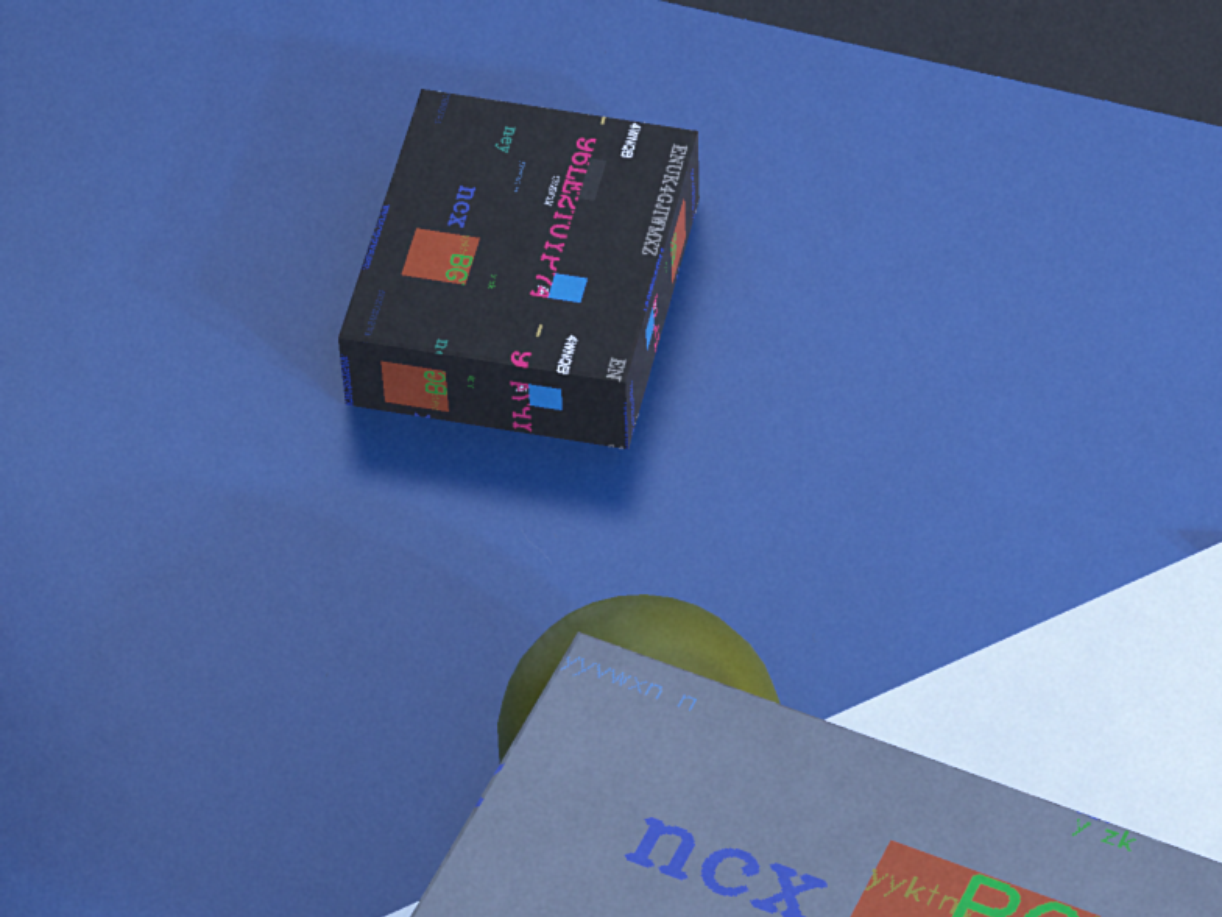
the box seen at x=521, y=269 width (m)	0.08
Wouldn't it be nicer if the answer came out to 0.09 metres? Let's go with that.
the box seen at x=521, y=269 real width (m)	0.08
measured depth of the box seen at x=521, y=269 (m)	1.27
